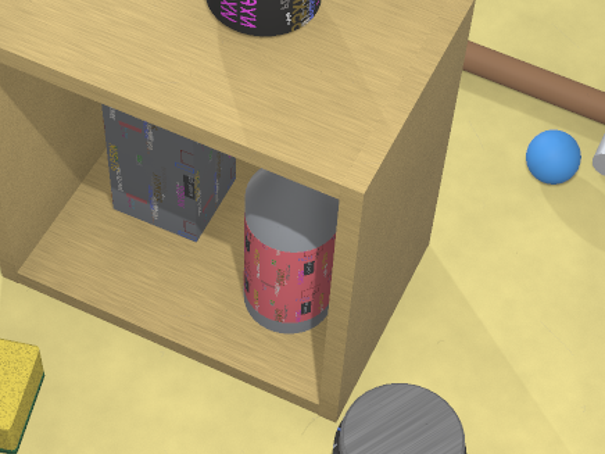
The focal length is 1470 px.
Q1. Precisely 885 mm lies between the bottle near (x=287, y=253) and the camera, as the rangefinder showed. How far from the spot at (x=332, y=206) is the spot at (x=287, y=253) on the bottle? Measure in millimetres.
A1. 40 mm

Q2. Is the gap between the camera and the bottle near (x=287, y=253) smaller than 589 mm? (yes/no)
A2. No

